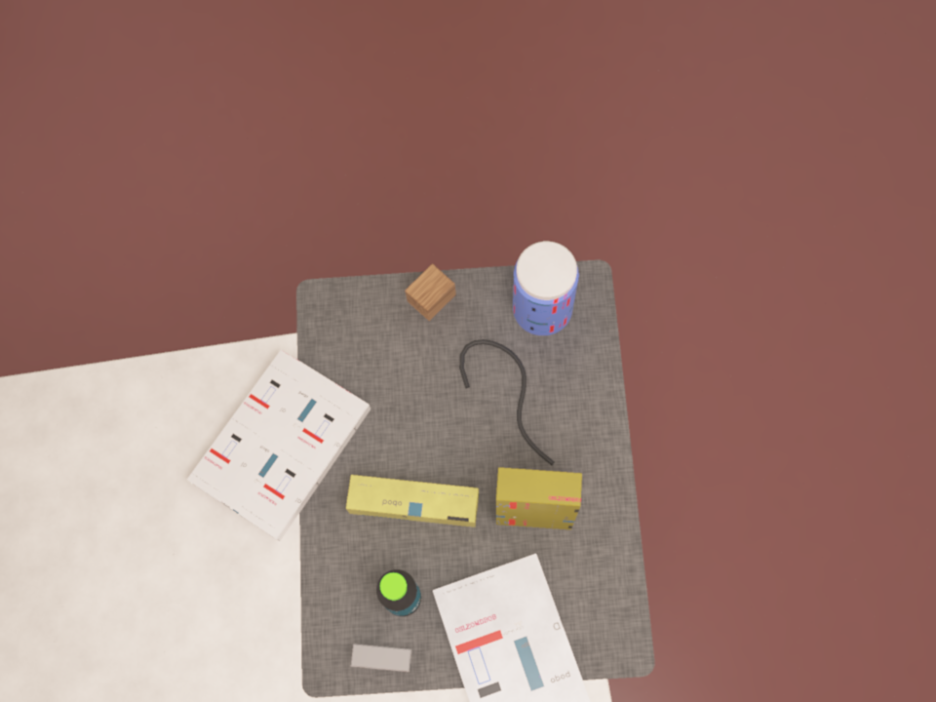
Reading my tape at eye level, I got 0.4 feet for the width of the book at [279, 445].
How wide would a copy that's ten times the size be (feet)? 4 feet
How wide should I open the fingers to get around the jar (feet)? 0.2 feet
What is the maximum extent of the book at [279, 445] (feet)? 0.6 feet
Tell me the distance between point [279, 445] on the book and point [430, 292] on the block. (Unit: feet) 0.8 feet
